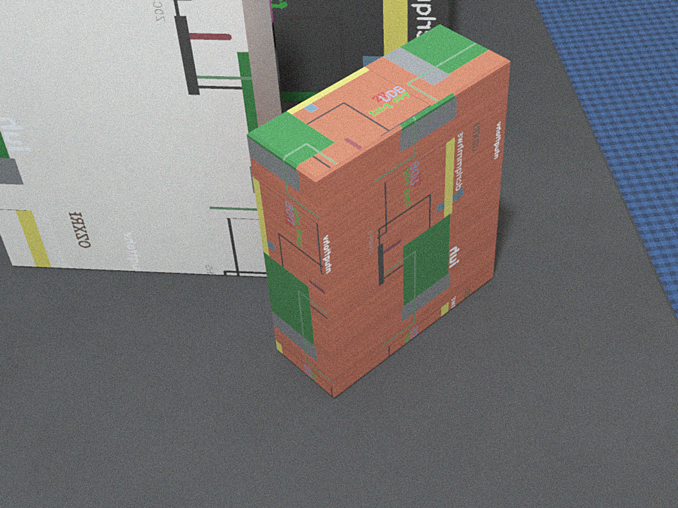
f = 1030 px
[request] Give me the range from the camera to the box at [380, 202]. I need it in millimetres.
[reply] I'd say 283 mm.
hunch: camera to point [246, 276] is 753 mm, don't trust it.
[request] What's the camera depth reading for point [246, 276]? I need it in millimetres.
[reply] Close to 361 mm.
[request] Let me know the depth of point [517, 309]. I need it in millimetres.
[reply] 344 mm or so.
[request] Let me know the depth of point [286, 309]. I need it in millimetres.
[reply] Estimated at 313 mm.
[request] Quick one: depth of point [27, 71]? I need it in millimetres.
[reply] Roughly 308 mm.
